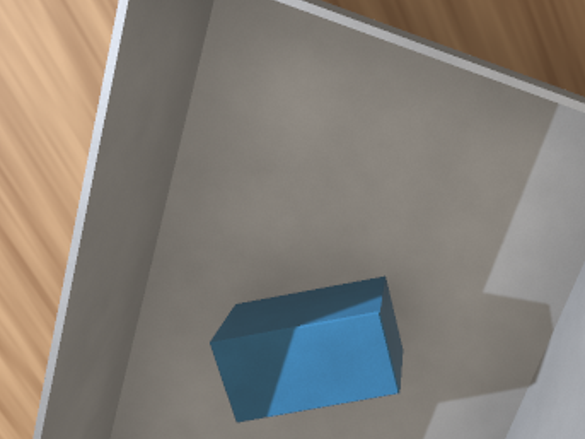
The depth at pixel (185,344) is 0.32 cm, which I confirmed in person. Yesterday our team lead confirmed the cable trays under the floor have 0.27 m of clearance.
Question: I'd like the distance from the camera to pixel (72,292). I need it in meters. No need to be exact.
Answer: That's 0.23 m.

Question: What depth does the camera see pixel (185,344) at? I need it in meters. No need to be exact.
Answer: That 0.32 cm doesn't fit this picture. I'd estimate 0.32 m.

